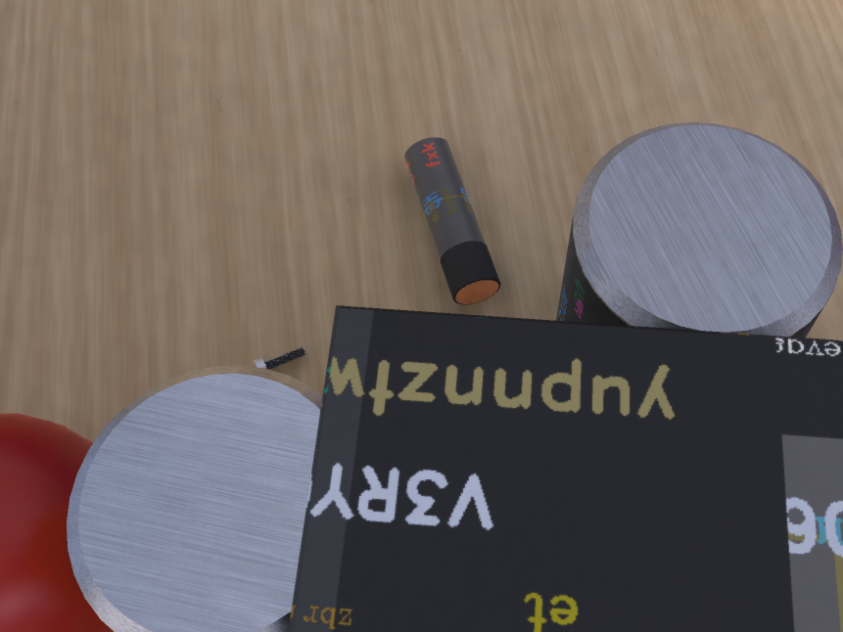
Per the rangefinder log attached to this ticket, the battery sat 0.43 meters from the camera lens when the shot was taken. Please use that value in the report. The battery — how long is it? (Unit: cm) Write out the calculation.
Depth ≈ 43.0 cm (given)
Edges: (424, 139), (480, 301)
Apparent span = √((480 − 424)² + (301 − 139)²) = 171 px
Focal length ≈ 1150 px
Actual span = depth × apparent span / focal length = 43.0 × 171 / 1150 = 6.4 cm
